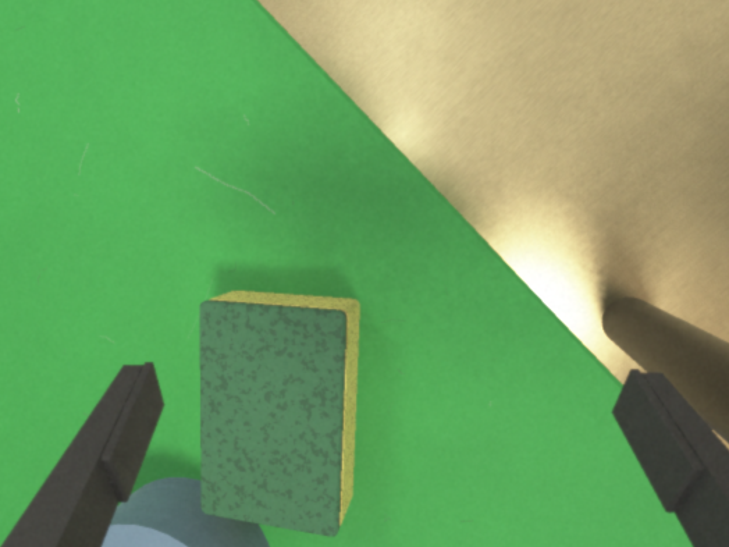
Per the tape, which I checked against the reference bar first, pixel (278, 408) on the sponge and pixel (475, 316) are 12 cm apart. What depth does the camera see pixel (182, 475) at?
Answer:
34.4 cm.
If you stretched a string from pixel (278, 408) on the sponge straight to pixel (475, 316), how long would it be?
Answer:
12 cm, as you mentioned.
